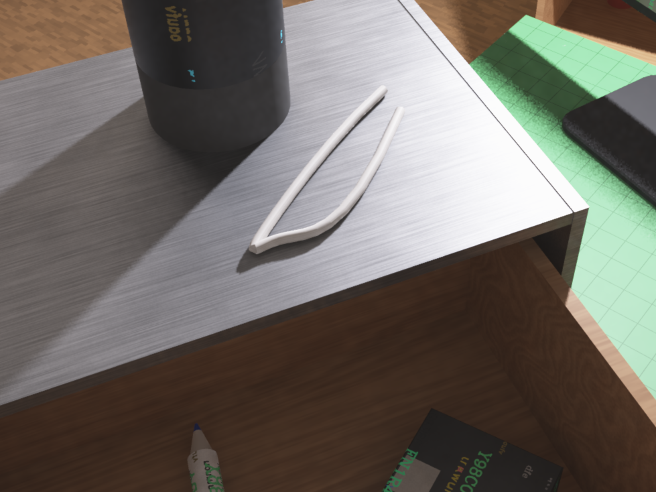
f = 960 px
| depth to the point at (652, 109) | 45.1 inches. |
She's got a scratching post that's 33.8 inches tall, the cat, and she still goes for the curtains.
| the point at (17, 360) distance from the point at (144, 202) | 4 inches. |
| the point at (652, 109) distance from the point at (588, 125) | 3.4 inches. |
